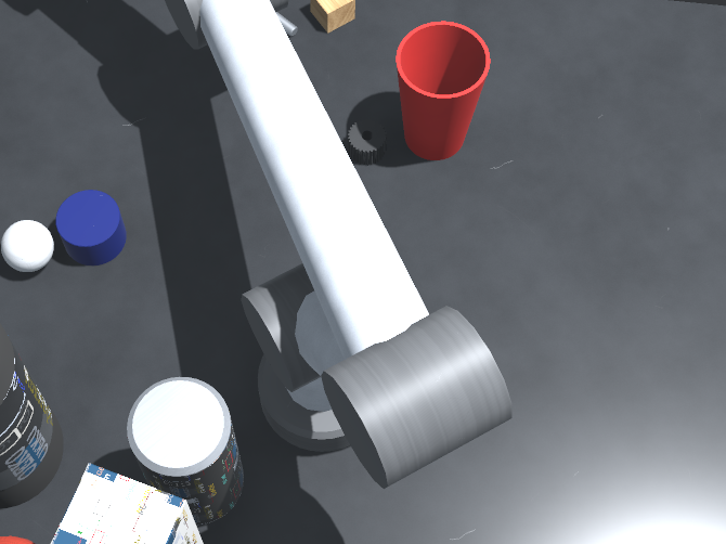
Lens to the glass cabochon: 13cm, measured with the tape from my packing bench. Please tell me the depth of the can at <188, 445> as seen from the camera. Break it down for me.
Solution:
True span ≈ 6.3 cm
Opposite edges: (137, 463), (235, 439)
Apparent span = sqrt((235 - 137)^2 + (463 - 439)^2) = 101 px
Focal length ≈ 1290 px
Depth = focal length * true span / apparent span = 1290 * 6.3 / 101 = 80.5 cm
